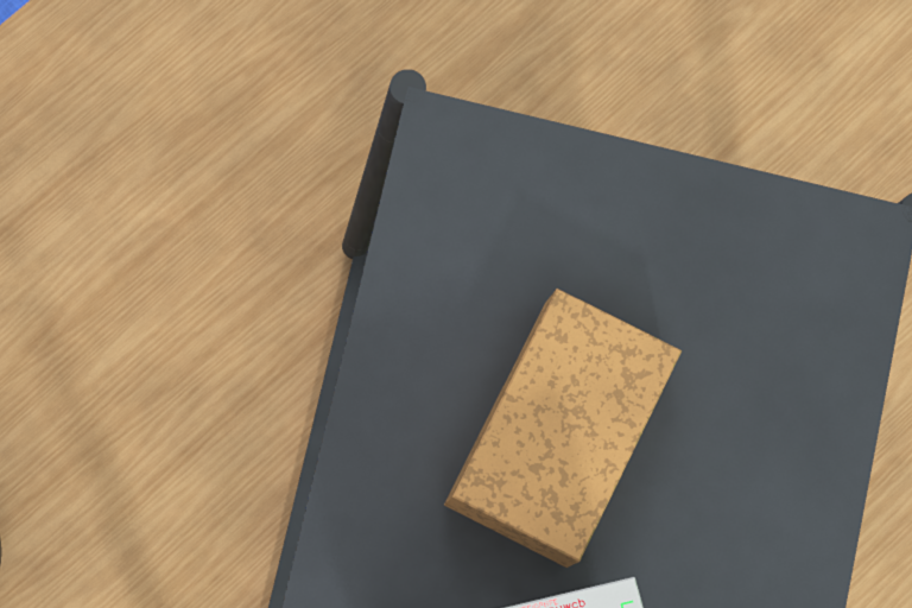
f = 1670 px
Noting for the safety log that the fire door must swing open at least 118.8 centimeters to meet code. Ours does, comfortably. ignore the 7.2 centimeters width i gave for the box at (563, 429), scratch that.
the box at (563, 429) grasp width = 6.2 centimeters.
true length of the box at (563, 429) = 10.8 centimeters.
